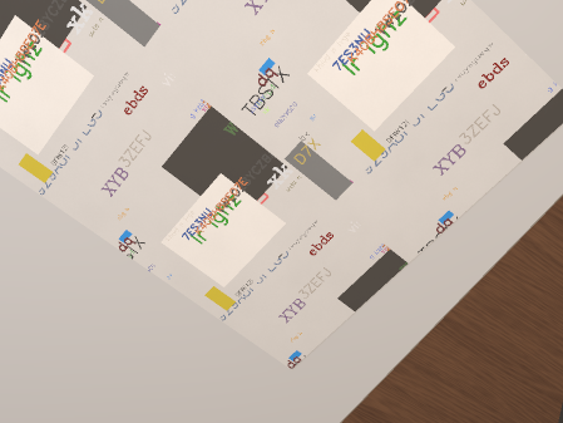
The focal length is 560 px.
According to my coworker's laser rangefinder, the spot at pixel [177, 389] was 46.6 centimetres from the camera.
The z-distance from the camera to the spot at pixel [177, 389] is 46.6 centimetres.
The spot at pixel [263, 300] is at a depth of 42.4 centimetres.
